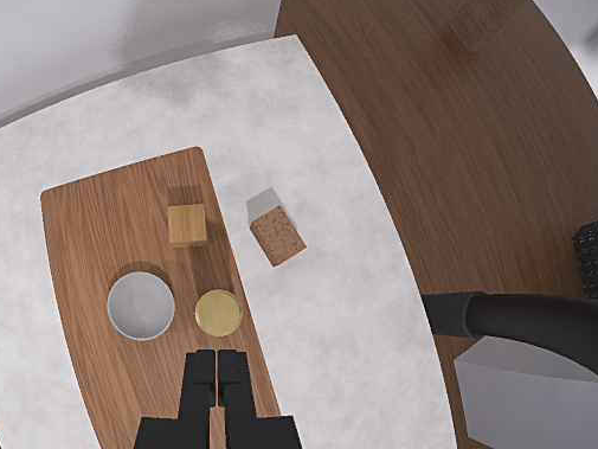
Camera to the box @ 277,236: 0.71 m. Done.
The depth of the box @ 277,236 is 0.71 m.
